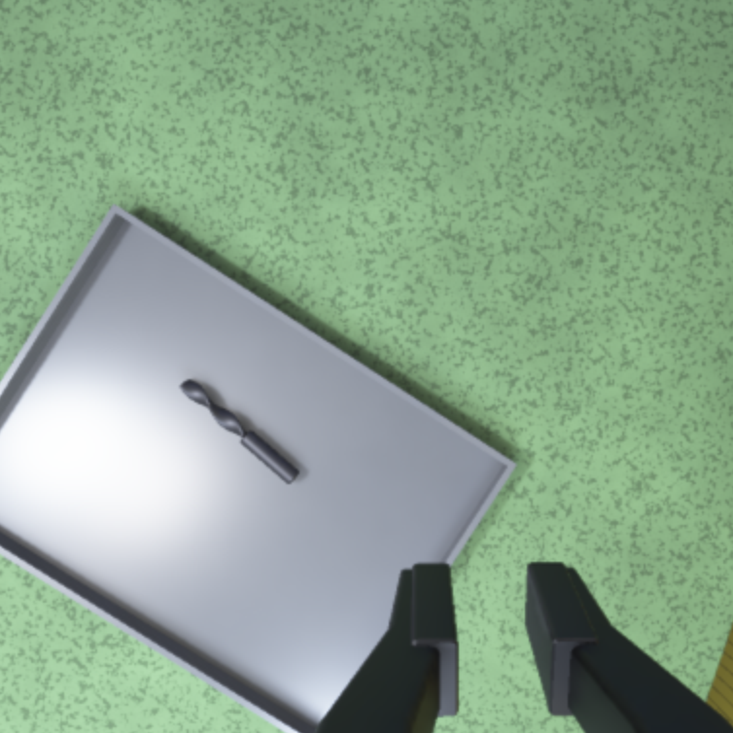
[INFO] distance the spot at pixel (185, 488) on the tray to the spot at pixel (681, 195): 0.323m.
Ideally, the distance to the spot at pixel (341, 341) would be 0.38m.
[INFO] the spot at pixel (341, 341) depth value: 0.362m.
